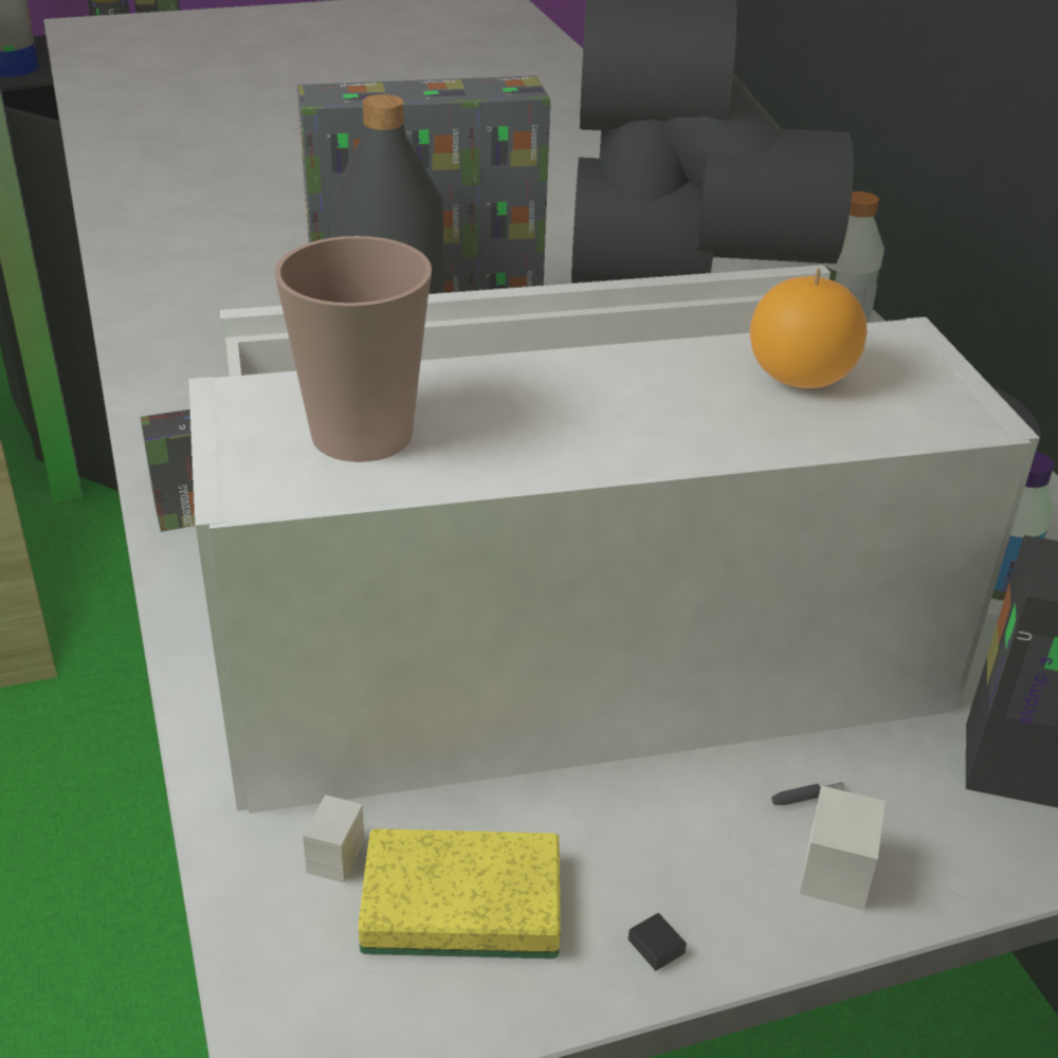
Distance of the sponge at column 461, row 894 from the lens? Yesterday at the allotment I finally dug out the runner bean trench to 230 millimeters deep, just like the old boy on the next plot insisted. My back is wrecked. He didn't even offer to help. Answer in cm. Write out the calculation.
Real size ~ 7.5 cm
Edges: (458, 955), (461, 830)
Size in the image = sqrt((461 - 458)**2 + (955 - 830)**2) = 125 px
Focal length ~ 1370 px
Depth = focal length * real size / size in the image = 1370 * 7.5 / 125 = 82.2 cm
